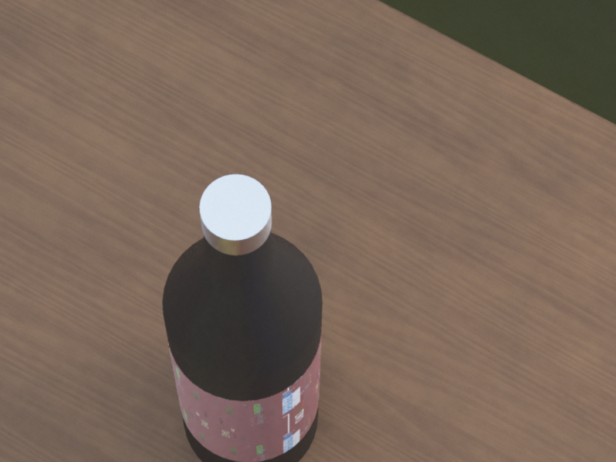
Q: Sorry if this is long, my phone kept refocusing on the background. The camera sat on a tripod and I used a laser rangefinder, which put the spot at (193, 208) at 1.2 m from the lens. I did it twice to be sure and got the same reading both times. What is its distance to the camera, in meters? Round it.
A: 1.2 m.
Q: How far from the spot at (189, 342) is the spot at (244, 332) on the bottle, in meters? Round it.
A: 0.03 m.
